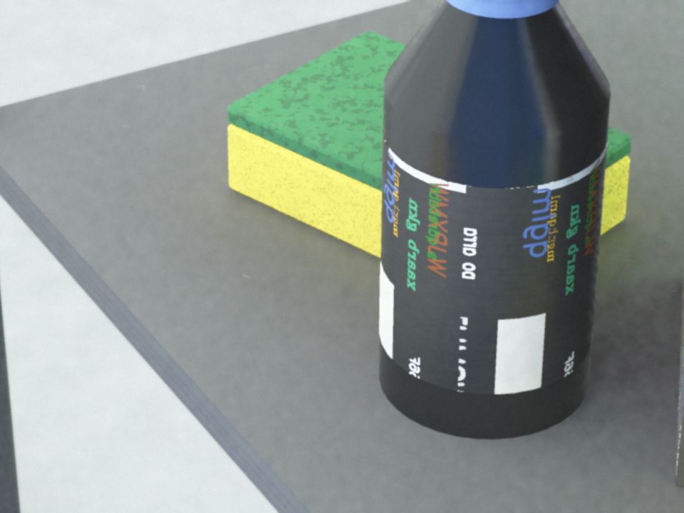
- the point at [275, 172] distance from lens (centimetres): 70.5
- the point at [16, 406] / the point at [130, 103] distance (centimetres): 148.7
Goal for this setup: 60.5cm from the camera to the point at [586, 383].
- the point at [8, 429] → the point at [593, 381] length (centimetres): 26.5
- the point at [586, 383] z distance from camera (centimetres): 63.2
